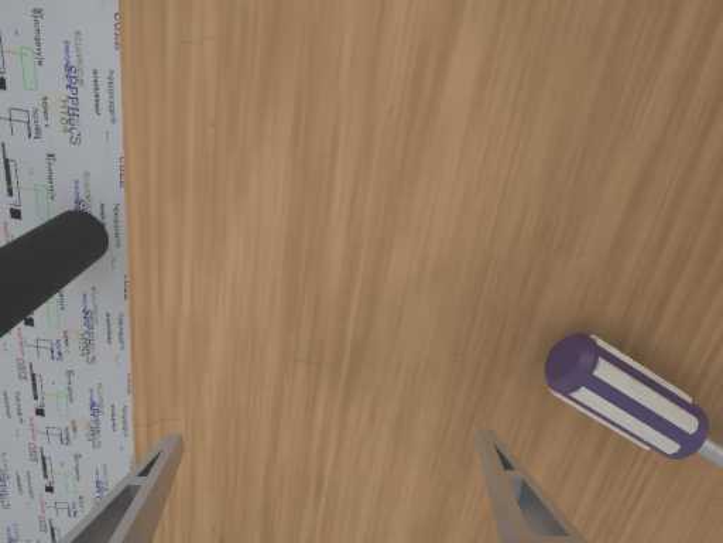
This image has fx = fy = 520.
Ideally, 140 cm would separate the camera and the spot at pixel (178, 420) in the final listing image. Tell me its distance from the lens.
22.1 cm
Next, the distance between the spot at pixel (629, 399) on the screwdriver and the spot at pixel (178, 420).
17.8 cm
